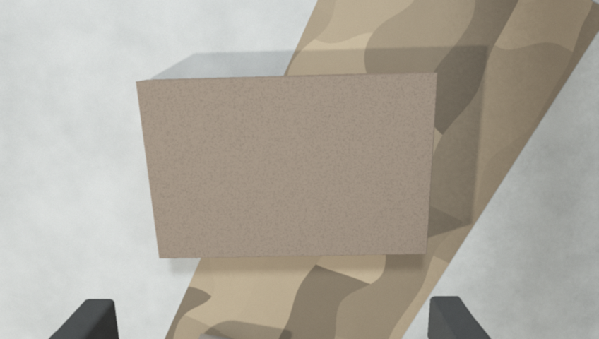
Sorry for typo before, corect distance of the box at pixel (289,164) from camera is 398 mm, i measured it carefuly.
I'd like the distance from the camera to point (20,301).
~482 mm
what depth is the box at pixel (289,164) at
398 mm
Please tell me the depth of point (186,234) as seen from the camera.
~420 mm
